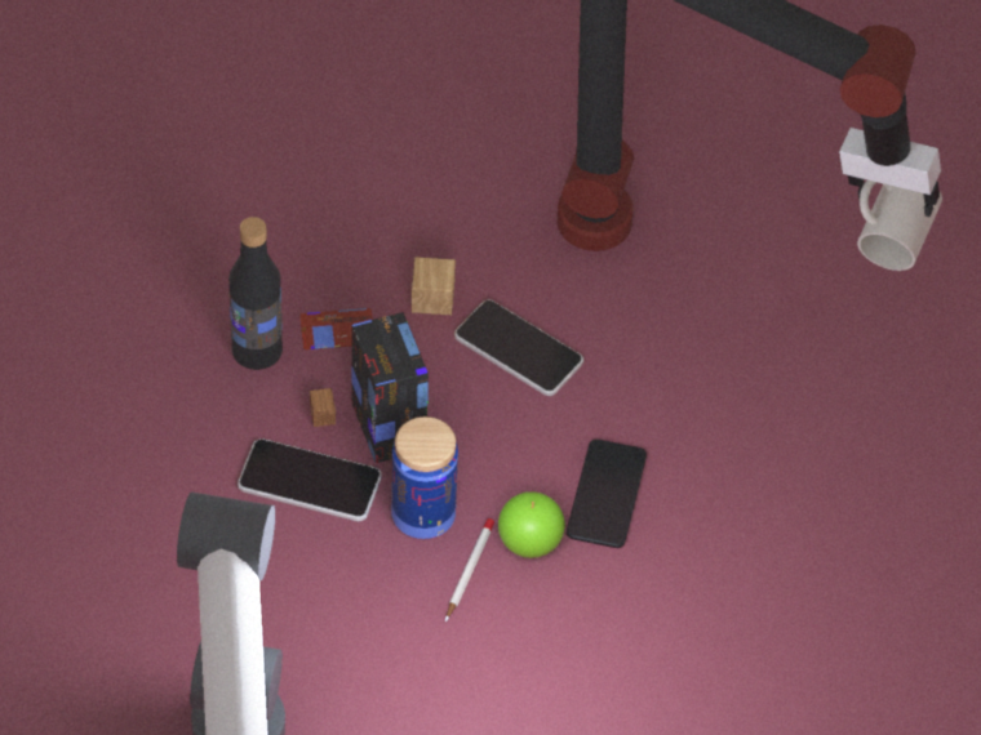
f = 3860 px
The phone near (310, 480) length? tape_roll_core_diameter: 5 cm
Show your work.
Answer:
Distance ≈ 445.3 cm
Opposite edges: (245, 463), (374, 496)
Span in the image = √((374 - 245)² + (496 - 463)²) = 133 px
True span = distance · span in the image / focal length = 445.3 · 133 / 3860 = 15.3 cm
